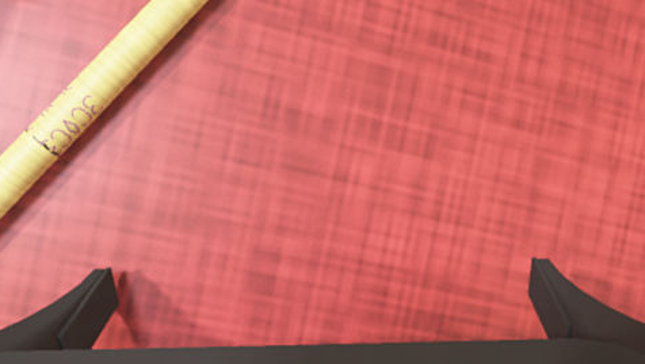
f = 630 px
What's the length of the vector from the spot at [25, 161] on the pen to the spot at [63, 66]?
In the real scene, the spot at [25, 161] on the pen and the spot at [63, 66] are separated by 0.025m, point to point.
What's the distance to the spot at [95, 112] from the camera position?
The spot at [95, 112] has a depth from the camera of 0.148m.
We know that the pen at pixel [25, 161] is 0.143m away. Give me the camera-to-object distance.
The pen at pixel [25, 161] sits 0.143m from the camera.
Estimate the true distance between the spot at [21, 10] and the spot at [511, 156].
The direct distance between the spot at [21, 10] and the spot at [511, 156] works out to 0.127m.
